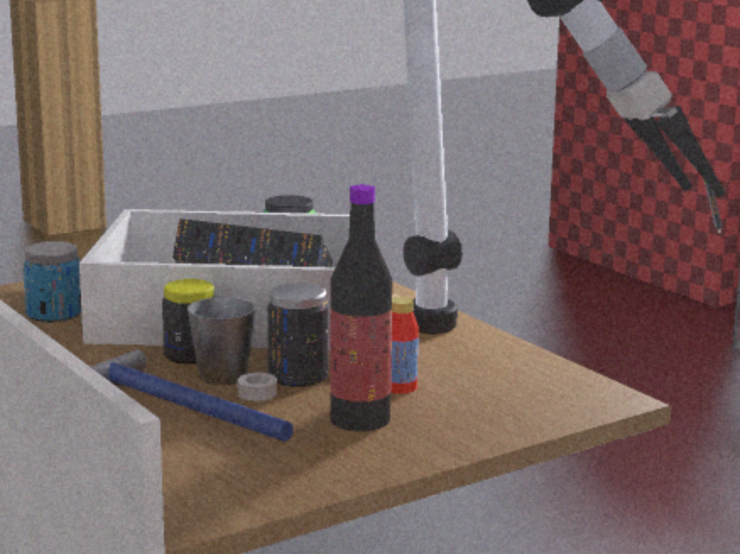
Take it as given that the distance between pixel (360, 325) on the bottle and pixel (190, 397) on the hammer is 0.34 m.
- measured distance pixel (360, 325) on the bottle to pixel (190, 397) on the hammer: 0.34 m
